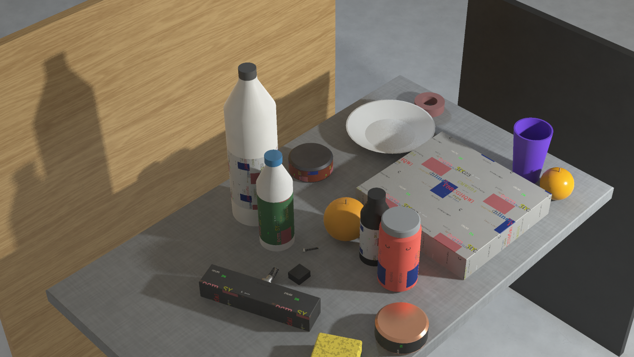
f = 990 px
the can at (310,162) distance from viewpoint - 185 cm
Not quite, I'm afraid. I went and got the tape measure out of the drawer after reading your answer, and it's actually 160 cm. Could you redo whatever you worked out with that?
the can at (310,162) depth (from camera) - 160 cm
